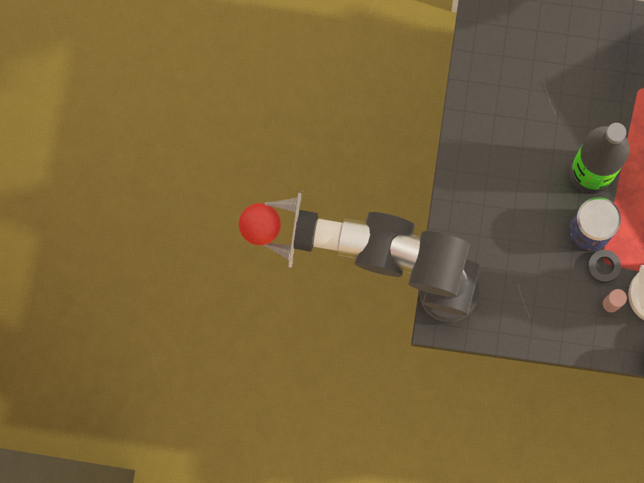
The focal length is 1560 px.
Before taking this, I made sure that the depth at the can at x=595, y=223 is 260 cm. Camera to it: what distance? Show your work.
Distance from the camera = 260.0 cm (given)
No estimate is needed, so the answer is 260.0 cm.
